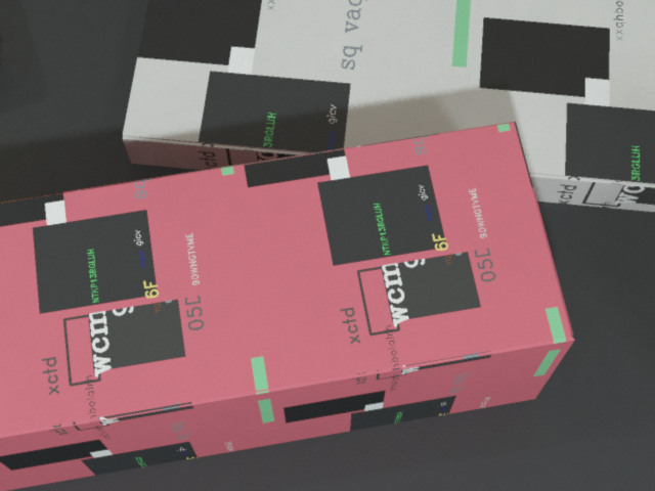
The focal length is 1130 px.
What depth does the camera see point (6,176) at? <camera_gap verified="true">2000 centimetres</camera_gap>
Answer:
Roughly 42.6 centimetres. The 2000 centimetres figure must have the wrong number or unit.
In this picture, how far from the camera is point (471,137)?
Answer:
Around 35.4 centimetres
